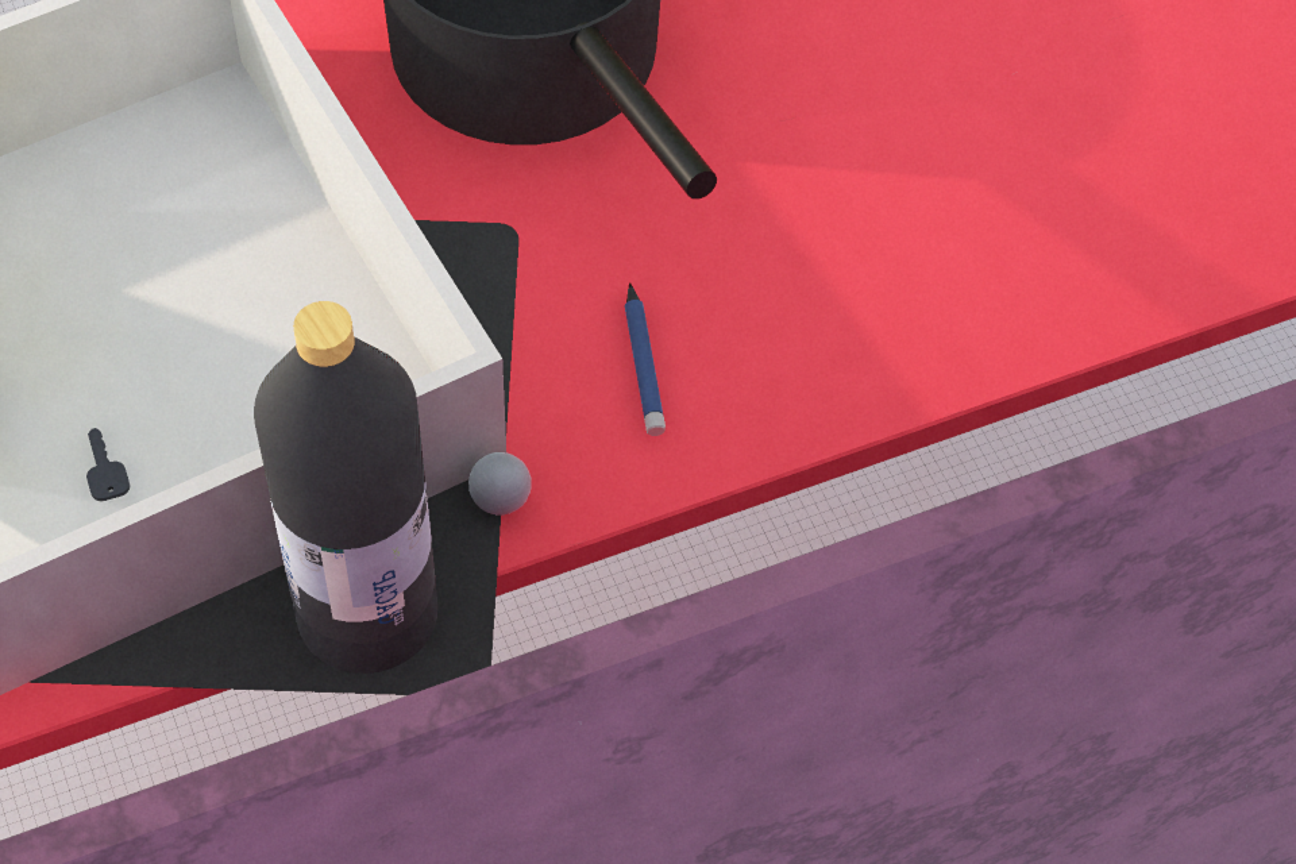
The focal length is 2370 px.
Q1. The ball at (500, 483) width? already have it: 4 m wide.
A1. About 4 cm, going by the photo. Is 4 m a typo?

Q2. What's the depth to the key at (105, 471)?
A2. Approximately 152 cm.

